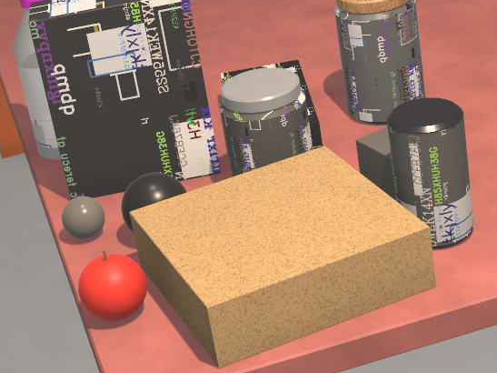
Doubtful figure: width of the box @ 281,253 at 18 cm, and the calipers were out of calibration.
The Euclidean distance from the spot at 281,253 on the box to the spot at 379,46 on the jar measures 35.9 cm.
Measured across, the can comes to 6.4 cm.
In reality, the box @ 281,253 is 22.2 cm wide.
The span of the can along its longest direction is 13.3 cm.
